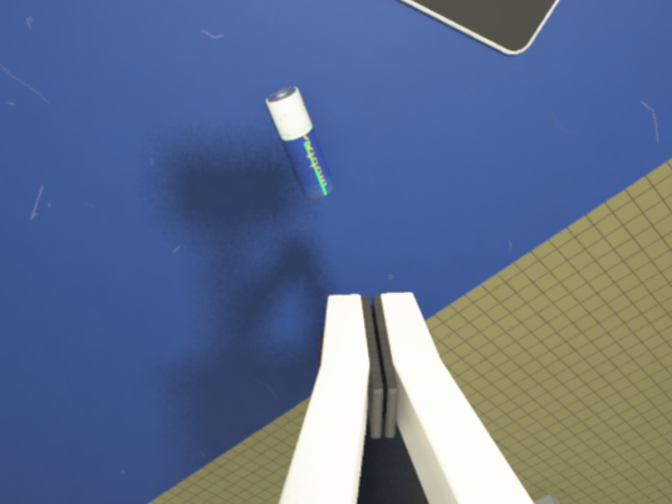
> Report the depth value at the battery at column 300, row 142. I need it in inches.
13
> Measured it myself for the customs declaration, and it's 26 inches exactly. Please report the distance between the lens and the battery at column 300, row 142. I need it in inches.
26
